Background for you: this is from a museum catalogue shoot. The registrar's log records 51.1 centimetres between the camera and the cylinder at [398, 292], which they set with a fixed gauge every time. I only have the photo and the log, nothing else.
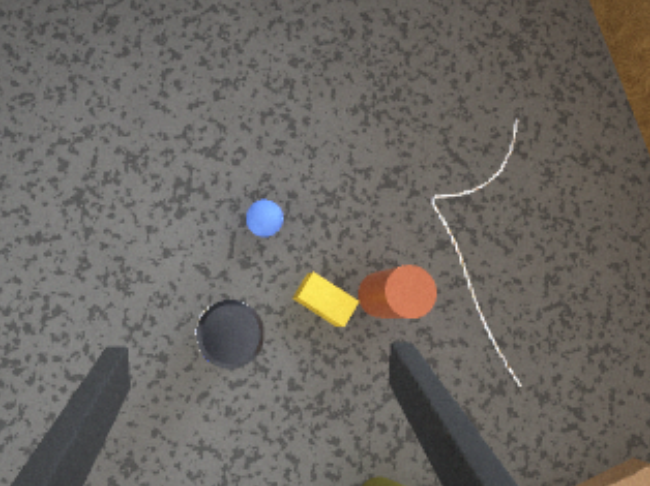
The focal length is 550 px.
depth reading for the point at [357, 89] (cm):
61.9
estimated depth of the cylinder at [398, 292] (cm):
51.1
